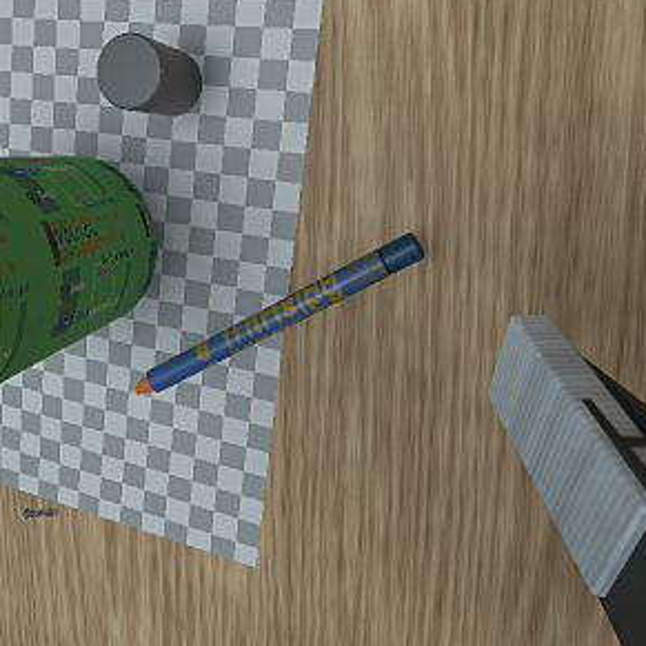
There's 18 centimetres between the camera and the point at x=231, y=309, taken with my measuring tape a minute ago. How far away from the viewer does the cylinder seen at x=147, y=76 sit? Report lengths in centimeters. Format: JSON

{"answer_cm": 13.5}

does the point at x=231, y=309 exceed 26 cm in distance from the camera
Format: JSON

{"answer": false}

